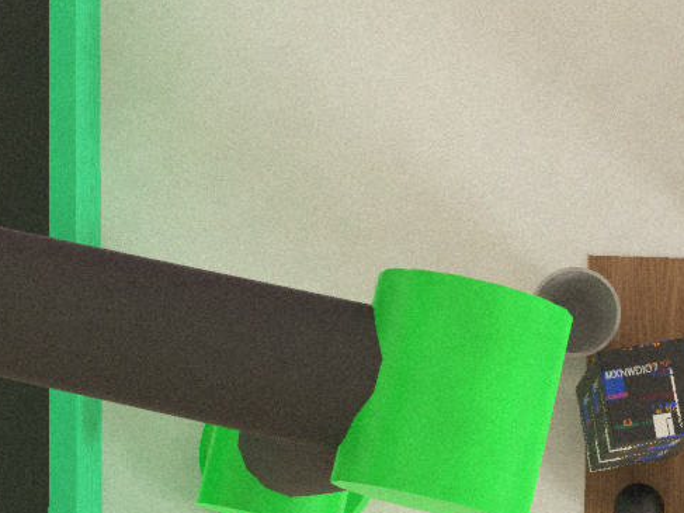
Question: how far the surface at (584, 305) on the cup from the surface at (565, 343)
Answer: 2.1 feet.

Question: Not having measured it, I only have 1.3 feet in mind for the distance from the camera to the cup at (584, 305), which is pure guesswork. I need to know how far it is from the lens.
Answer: 6.4 feet.

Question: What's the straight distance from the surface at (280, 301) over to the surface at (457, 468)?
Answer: 0.5 feet.

